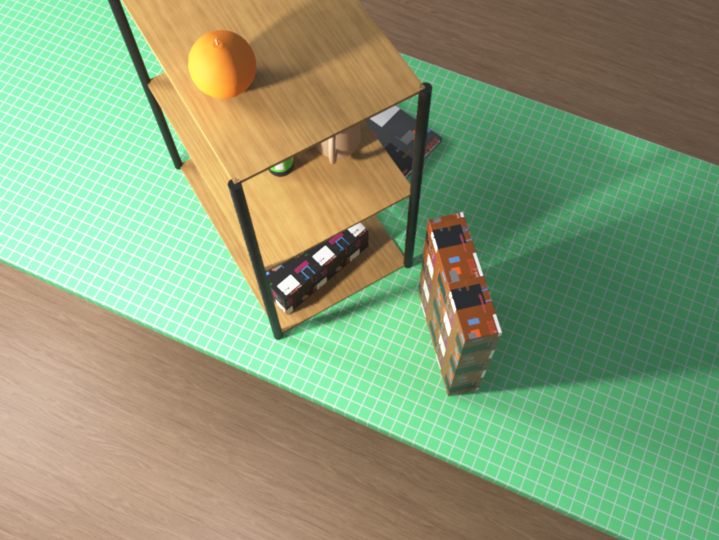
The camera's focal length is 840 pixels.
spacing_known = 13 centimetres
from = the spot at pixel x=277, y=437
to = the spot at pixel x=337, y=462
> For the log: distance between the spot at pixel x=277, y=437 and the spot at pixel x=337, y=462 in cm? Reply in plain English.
From what you told me, 13 centimetres.
